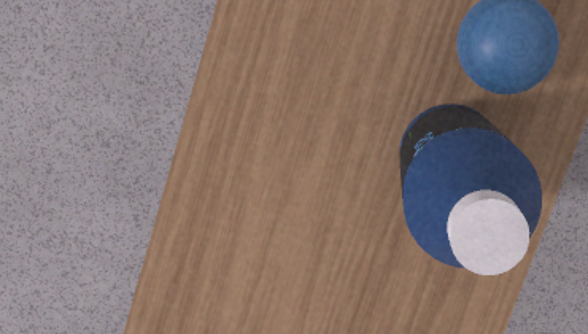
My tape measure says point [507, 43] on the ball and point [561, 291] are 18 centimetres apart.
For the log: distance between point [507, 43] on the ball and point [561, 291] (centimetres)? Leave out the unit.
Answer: 18
